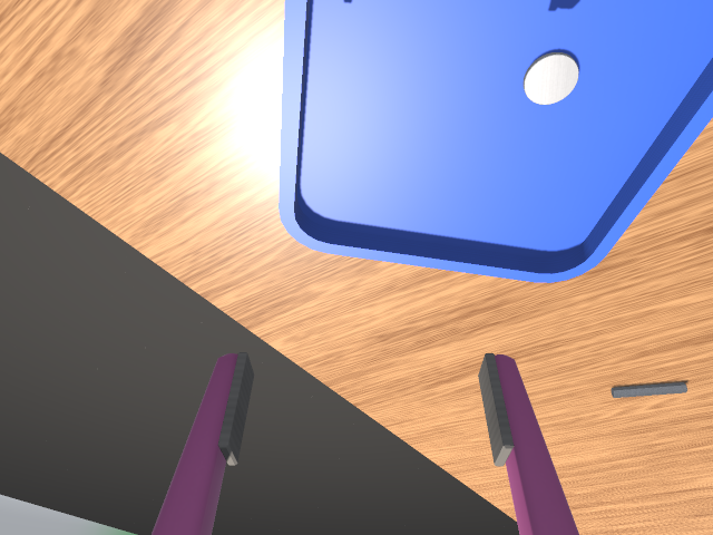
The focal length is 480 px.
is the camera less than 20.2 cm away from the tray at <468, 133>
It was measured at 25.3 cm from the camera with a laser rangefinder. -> No
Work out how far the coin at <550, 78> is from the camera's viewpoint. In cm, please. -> About 22.6 cm
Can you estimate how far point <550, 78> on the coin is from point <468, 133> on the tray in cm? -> About 4.7 cm
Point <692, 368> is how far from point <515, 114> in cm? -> About 32.1 cm
